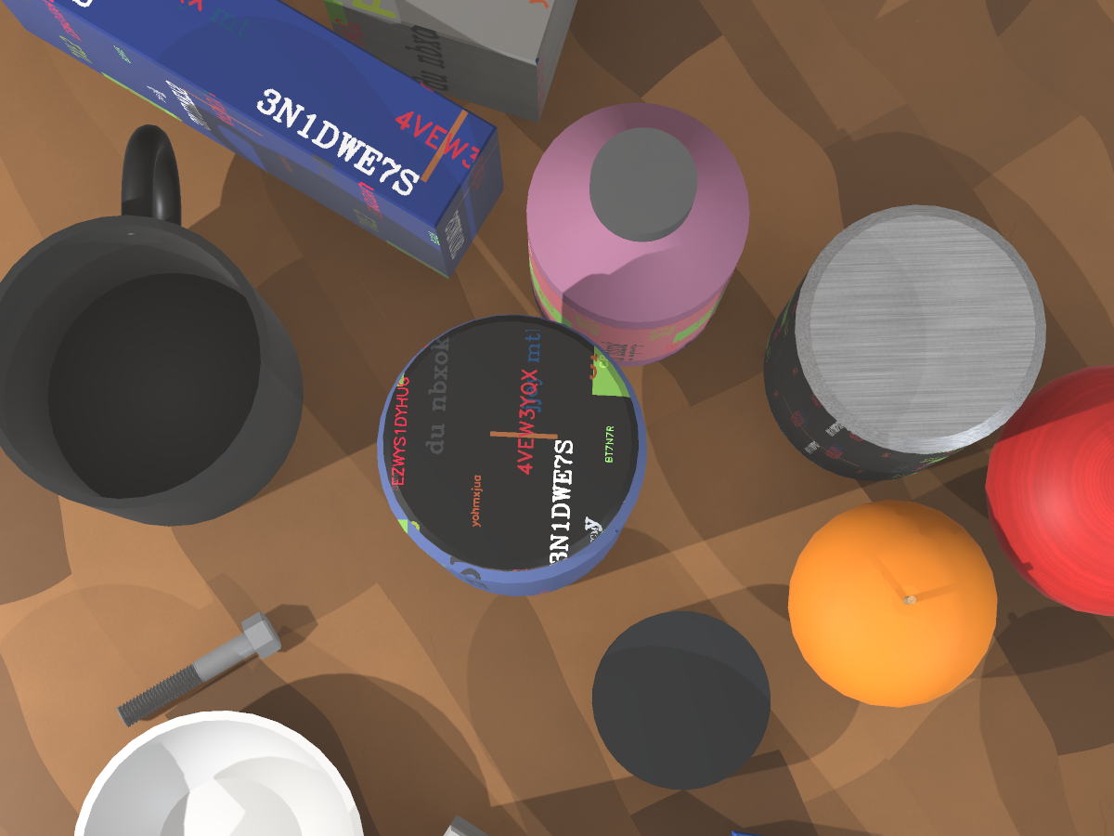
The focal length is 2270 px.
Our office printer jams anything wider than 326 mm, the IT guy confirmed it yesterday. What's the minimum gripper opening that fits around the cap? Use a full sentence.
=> The span of the cap from edge to edge is 58 mm.
